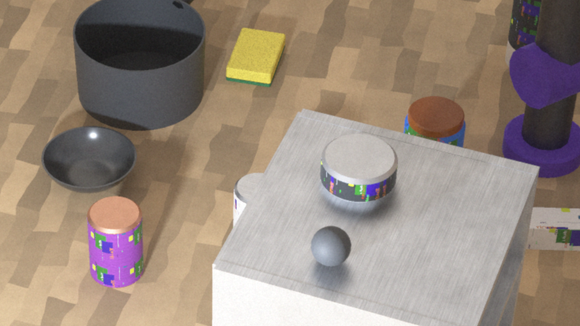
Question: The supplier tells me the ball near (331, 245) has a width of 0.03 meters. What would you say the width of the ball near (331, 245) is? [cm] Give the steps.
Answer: Real span = 3.0 cm (your figure)
No estimate is needed, so the answer is 3.0 cm.
